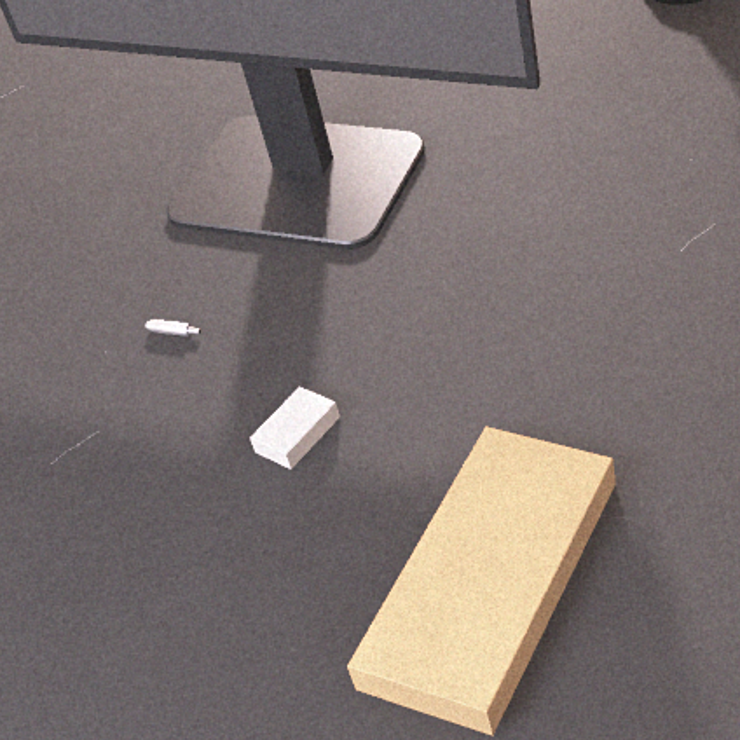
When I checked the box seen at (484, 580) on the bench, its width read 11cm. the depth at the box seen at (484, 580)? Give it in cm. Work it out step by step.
Physical size = 11.0 cm (as stated)
Endpoints: (420, 541), (554, 608)
Size in the image = sqrt((554 - 420)**2 + (608 - 541)**2) = 150 px
Focal length ~ 1440 px
Depth = focal length * physical size / size in the image = 1440 * 11.0 / 150 = 105.6 cm
